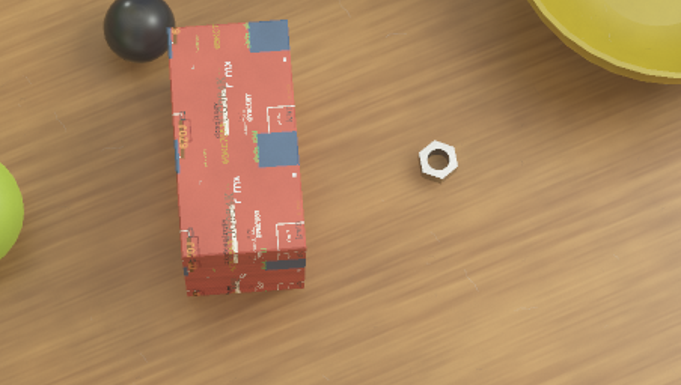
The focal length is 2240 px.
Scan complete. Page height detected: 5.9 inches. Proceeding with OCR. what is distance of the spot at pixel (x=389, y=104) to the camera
About 48.6 inches.

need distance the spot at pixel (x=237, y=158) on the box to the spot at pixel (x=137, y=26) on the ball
About 4.5 inches.

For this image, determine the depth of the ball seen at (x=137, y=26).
About 47.4 inches.

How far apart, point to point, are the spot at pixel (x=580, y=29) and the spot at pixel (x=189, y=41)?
About 8.8 inches.

